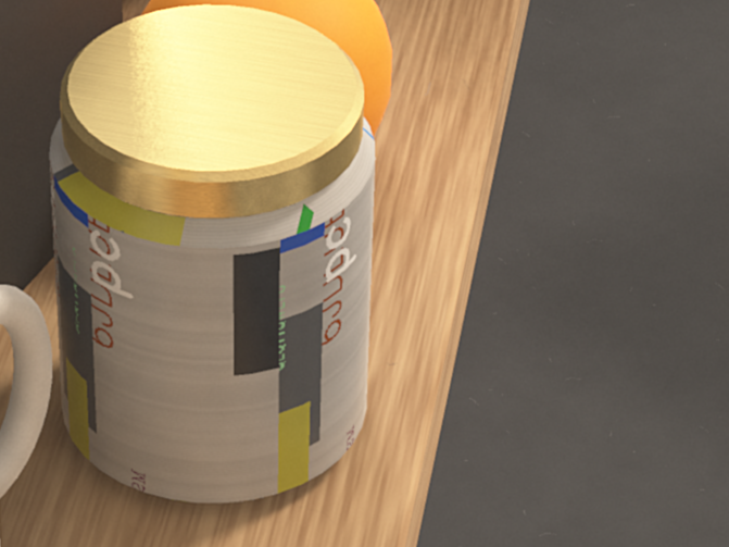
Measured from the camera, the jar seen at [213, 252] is 754 millimetres away.
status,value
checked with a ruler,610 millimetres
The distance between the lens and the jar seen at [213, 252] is 610 millimetres.
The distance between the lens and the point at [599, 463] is 1645 millimetres.
